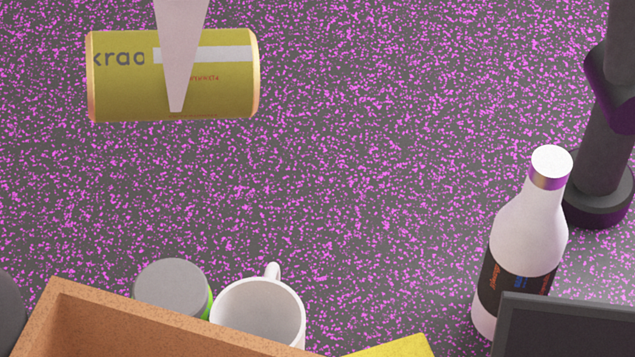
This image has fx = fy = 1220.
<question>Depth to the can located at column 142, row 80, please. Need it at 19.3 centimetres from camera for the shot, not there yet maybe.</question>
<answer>about 85.2 centimetres</answer>
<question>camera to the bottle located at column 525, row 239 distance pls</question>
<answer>about 94.8 centimetres</answer>
